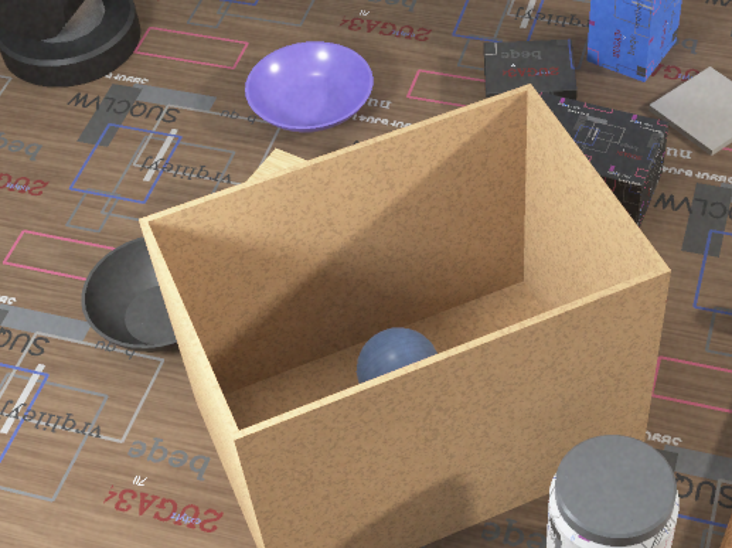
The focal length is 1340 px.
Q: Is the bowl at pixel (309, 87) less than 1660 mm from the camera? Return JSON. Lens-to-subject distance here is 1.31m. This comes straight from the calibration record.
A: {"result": true}
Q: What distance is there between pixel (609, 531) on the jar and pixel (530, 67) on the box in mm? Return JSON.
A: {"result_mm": 575}
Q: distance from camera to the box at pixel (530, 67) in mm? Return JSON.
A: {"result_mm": 1277}
